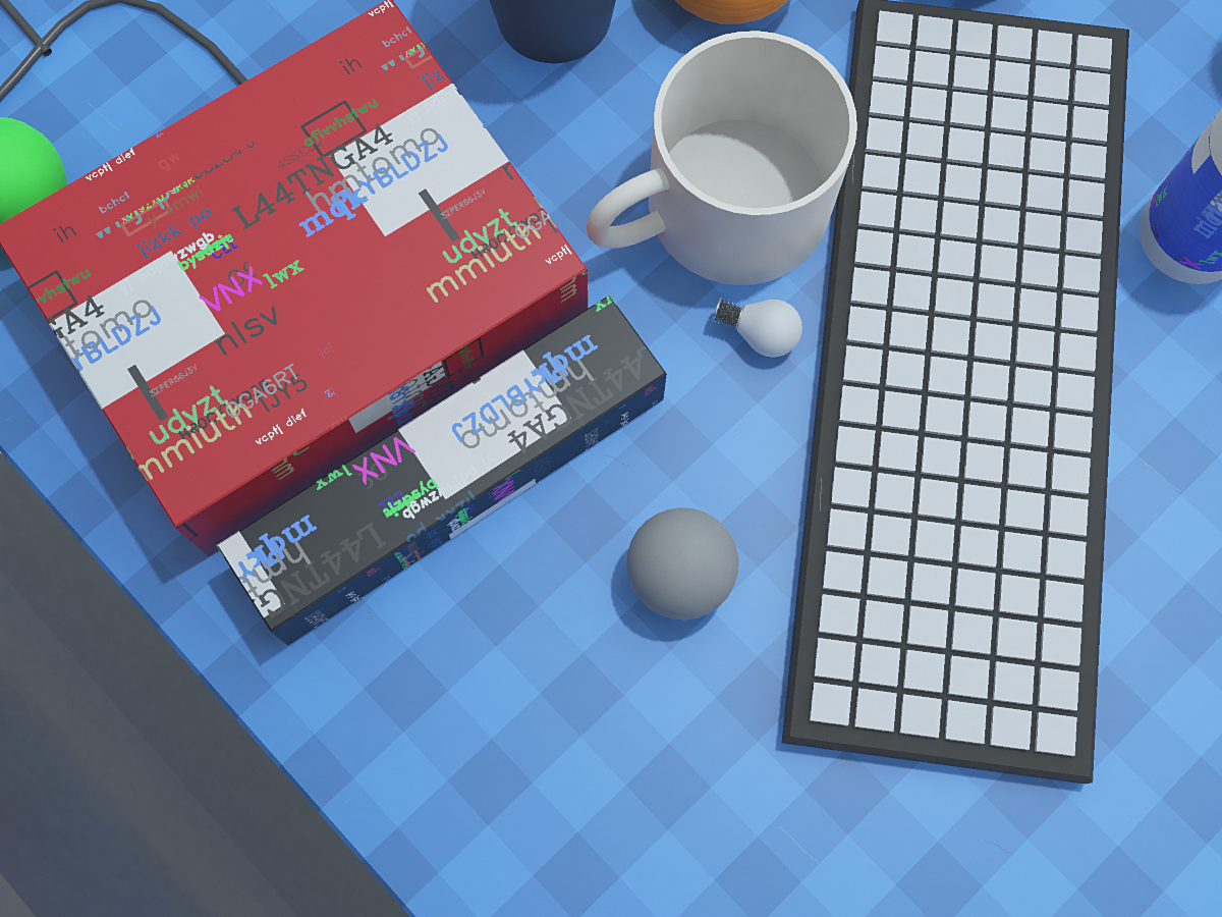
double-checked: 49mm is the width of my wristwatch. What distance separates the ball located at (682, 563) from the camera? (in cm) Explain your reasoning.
True size ≈ 4.6 cm
Endpoints: (643, 524), (721, 602)
Size in the image = √((721 - 643)² + (602 - 524)²) = 110 px
Focal length ≈ 1560 px
Depth = focal length × true size / size in the image = 1560 × 4.6 / 110 = 65.2 cm
